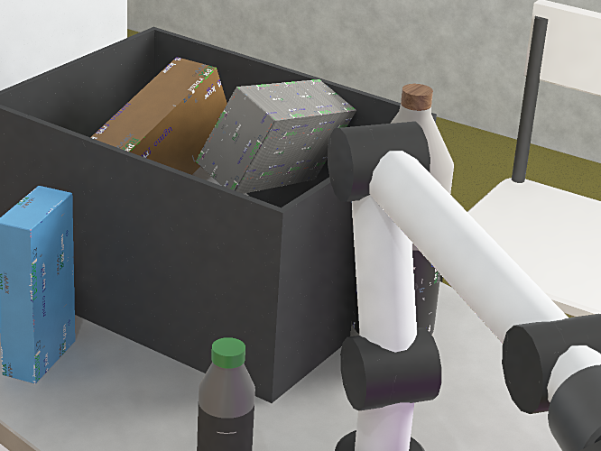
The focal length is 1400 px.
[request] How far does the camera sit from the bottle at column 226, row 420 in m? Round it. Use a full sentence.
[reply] Measured from the camera, the bottle at column 226, row 420 is 1.3 meters away.
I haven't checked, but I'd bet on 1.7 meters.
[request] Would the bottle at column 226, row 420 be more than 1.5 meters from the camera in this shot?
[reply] nope
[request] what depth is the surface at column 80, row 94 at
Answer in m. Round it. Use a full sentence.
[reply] Seen from the camera, the surface at column 80, row 94 lies at a depth of 1.6 meters.
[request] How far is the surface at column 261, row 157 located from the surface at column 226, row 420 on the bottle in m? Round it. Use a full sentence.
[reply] Taking depth into account, the surface at column 226, row 420 on the bottle and the surface at column 261, row 157 are 0.3 meters apart.
